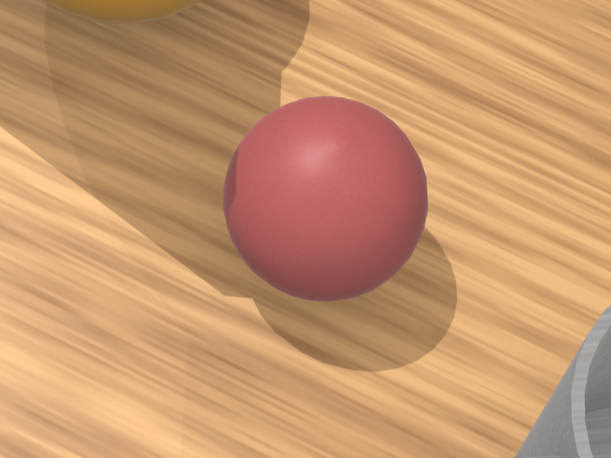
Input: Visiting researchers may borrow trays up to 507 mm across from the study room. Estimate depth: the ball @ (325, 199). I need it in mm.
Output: 431 millimetres
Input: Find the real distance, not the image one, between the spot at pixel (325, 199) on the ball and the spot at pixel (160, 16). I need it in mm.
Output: 90 millimetres
